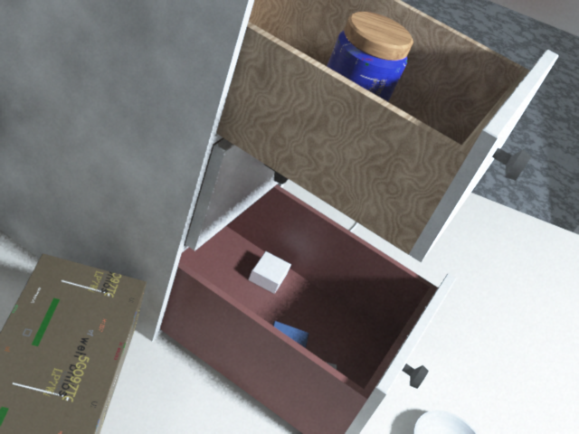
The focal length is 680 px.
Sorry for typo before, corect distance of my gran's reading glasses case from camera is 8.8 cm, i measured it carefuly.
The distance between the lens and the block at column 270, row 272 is 86.6 cm.
